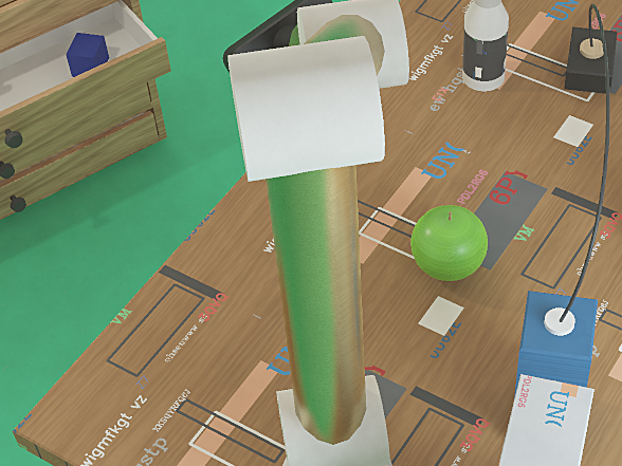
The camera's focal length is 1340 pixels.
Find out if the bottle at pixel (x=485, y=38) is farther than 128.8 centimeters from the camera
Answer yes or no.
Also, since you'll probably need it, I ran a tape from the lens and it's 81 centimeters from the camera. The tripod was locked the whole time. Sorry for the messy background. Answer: No
